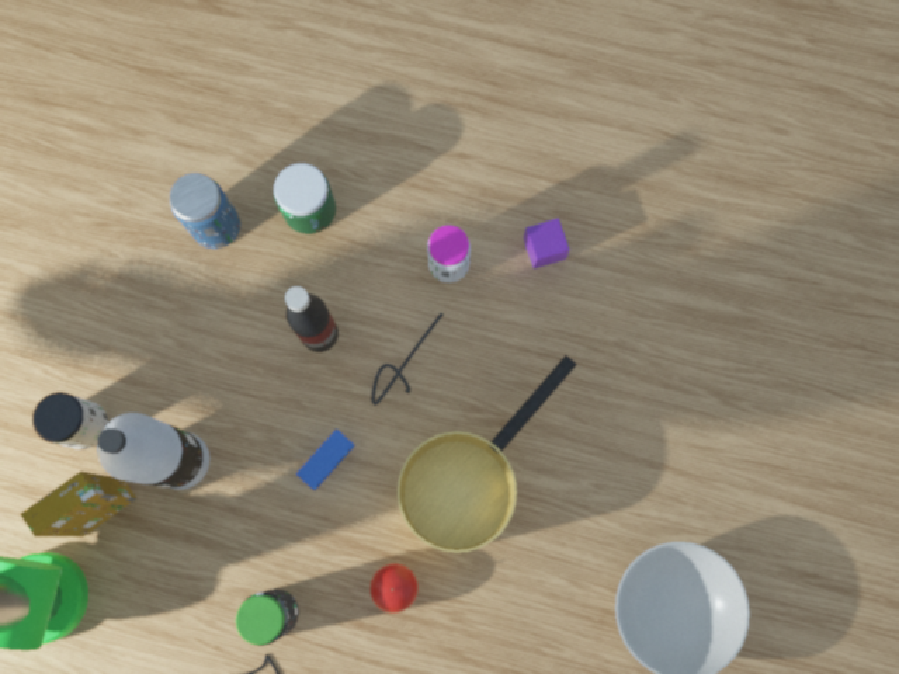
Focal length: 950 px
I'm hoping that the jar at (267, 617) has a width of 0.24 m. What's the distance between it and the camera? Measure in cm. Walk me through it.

Real size ≈ 6.6 cm
Endpoints: (256, 594), (278, 638)
Size in the image = √((278 − 256)² + (638 − 594)²) = 49 px
Distance = focal length × real size / size in the image = 950 × 6.6 / 49 = 128.0 cm
